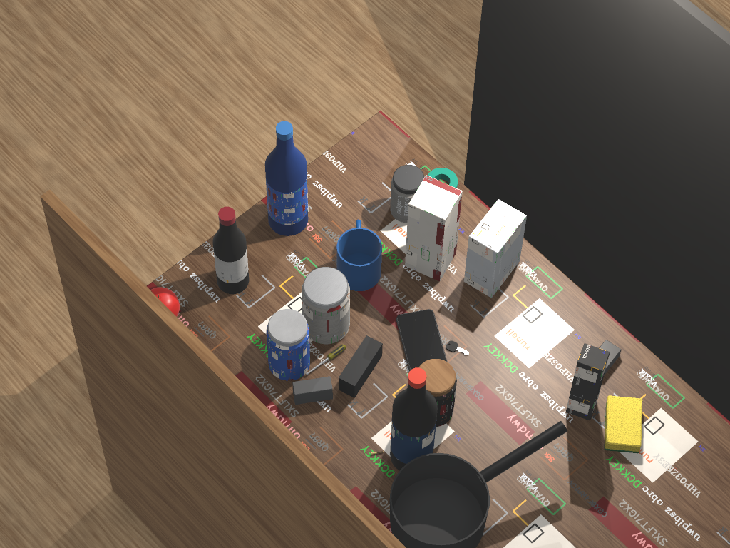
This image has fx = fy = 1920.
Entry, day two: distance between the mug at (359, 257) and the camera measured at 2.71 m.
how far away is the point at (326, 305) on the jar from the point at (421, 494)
about 0.28 m

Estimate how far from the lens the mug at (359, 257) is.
2.71 m

